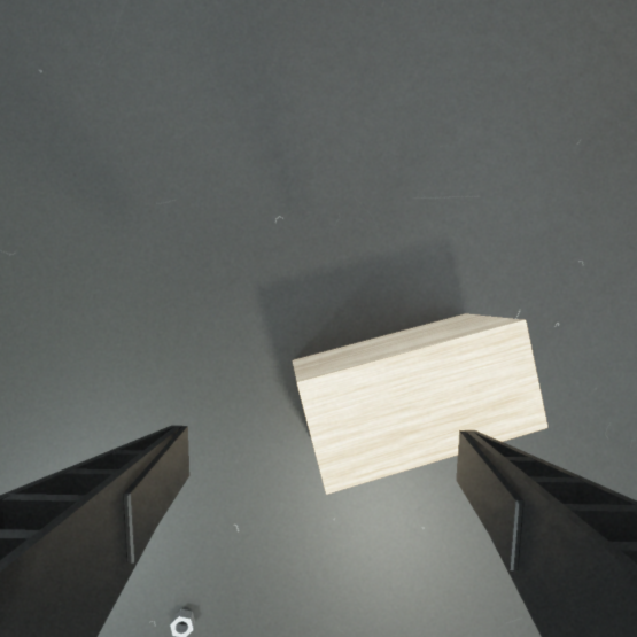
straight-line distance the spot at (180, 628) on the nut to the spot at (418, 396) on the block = 22.3 centimeters
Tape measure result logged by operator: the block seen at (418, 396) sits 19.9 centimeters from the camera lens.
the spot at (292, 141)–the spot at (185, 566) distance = 28 centimeters
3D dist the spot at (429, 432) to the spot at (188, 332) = 15.4 centimeters
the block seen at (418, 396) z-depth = 19.9 centimeters
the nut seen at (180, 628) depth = 25.7 centimeters
